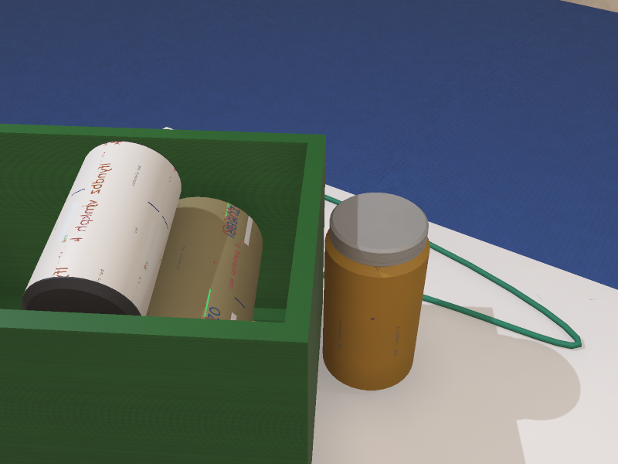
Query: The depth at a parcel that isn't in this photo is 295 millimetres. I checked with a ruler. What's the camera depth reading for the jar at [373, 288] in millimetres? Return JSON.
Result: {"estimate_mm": 435}
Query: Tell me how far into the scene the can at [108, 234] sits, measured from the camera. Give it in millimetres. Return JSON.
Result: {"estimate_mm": 366}
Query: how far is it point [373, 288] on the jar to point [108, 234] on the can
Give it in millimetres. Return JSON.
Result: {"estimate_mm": 172}
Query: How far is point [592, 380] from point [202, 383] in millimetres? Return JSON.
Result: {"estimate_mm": 328}
